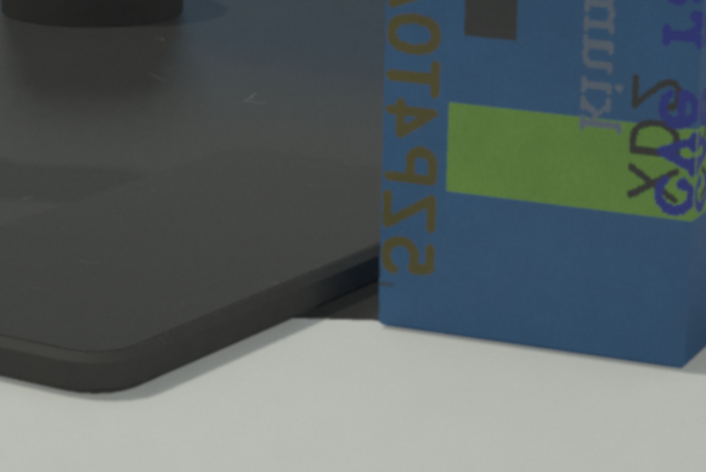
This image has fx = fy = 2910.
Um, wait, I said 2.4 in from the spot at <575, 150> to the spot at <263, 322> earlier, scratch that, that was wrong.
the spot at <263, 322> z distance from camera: 22.8 in
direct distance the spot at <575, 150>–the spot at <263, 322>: 2.8 in
